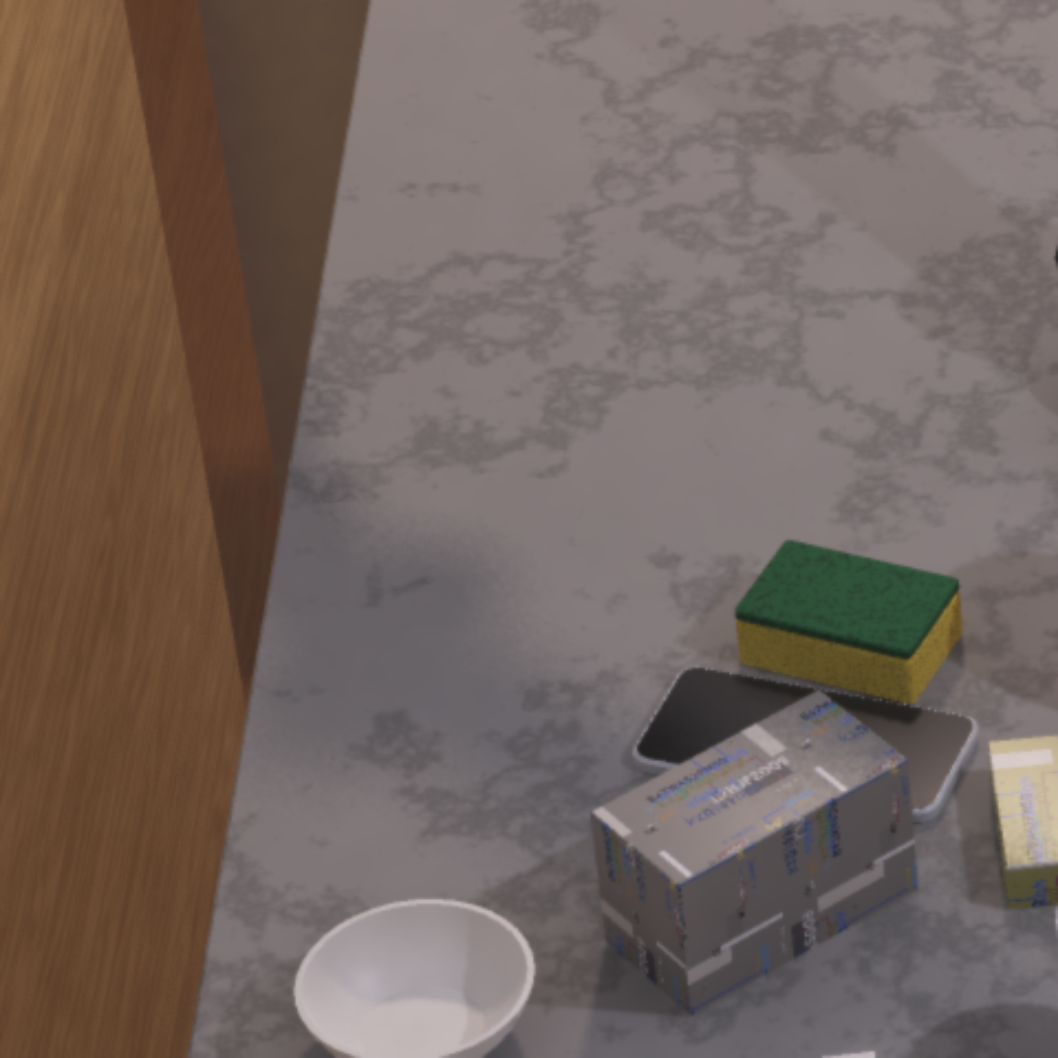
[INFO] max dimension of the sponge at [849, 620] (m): 0.1
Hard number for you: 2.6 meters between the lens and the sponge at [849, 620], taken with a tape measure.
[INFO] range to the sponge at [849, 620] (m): 2.6
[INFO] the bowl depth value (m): 2.46
